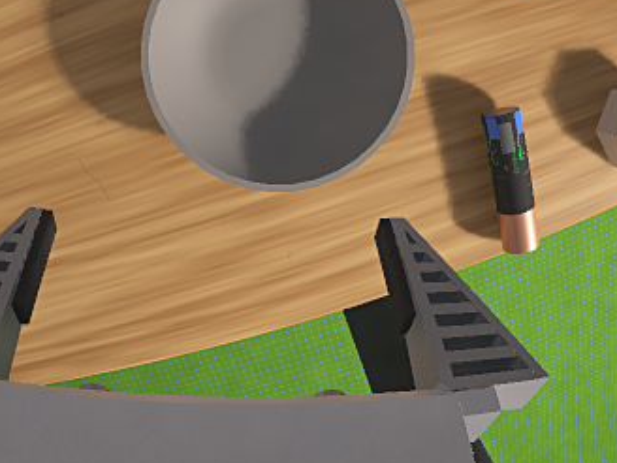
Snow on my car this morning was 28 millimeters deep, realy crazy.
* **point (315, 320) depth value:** 1158 millimeters
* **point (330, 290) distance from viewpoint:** 256 millimeters
